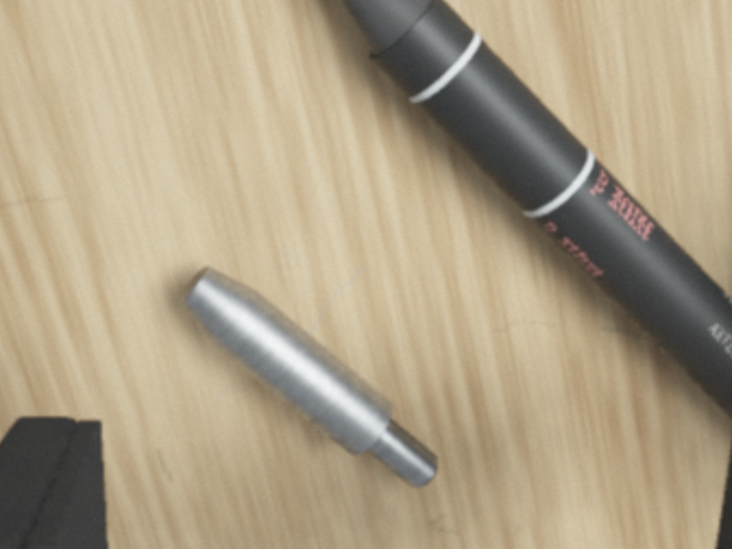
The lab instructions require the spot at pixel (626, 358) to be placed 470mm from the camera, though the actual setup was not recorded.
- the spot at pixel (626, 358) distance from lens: 149mm
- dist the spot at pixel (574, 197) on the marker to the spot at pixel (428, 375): 35mm
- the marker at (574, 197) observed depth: 127mm
